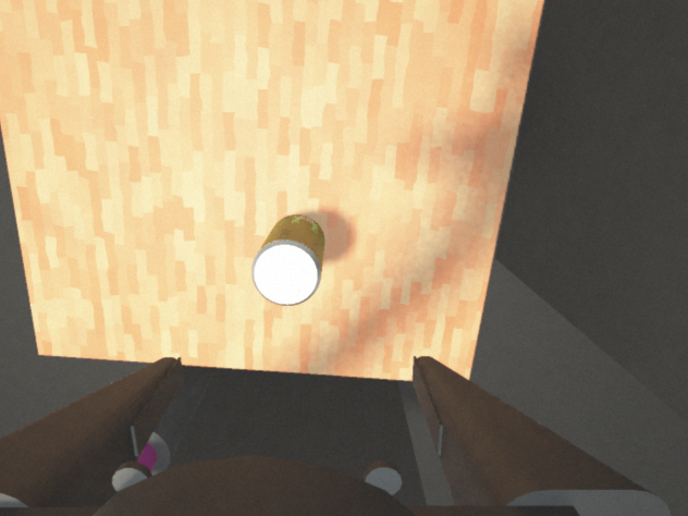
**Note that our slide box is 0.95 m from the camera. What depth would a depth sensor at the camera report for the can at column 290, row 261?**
Its depth is about 0.382 m.

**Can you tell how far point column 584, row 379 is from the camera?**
1.324 m from the camera.

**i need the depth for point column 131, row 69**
The camera is 0.441 m from point column 131, row 69.

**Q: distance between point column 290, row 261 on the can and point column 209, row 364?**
Looks like 0.255 m.

